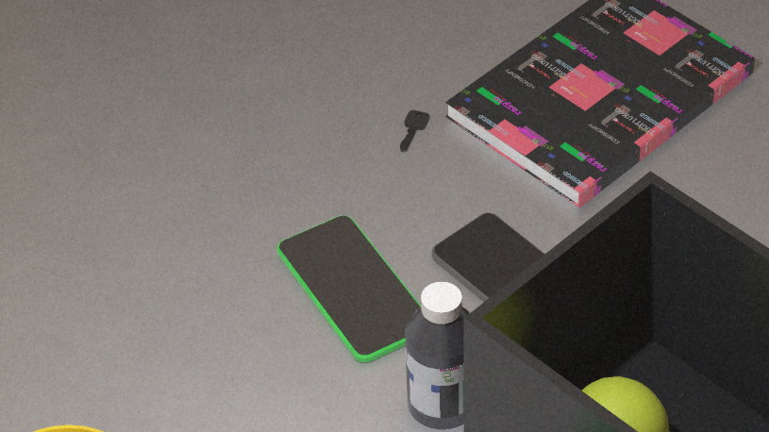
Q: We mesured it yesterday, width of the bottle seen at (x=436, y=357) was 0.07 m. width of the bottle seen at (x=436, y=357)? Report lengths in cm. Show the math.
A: Real size: about 7.0 cm (given)
There's nothing to calculate: the width is 7.0 cm.
